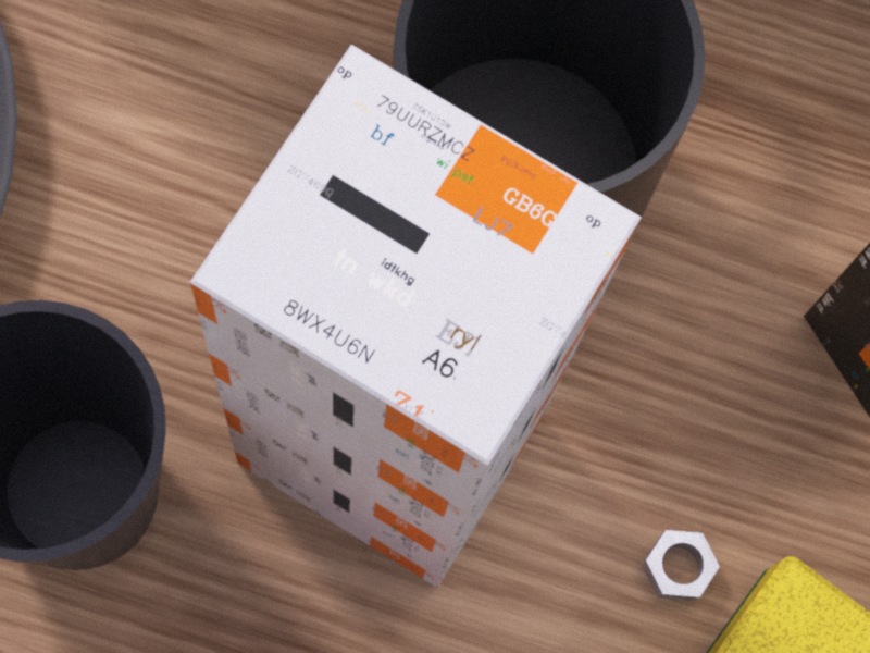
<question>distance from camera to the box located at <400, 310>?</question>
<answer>408mm.</answer>
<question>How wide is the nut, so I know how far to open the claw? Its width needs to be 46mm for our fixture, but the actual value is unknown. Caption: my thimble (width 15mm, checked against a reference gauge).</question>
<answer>19mm.</answer>
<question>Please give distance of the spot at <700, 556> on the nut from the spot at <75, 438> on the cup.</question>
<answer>193mm.</answer>
